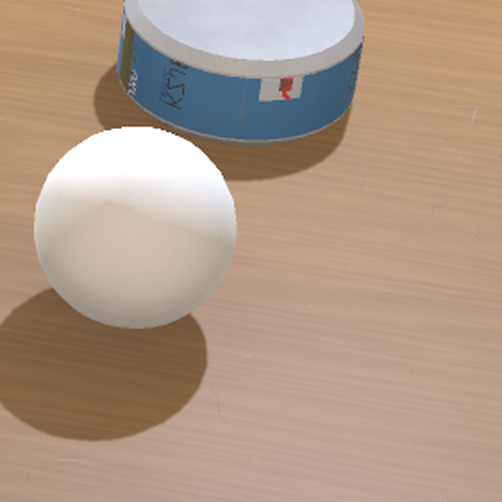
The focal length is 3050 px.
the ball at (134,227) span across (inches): 2.4
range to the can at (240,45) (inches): 41.5
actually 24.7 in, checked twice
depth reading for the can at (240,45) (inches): 24.7
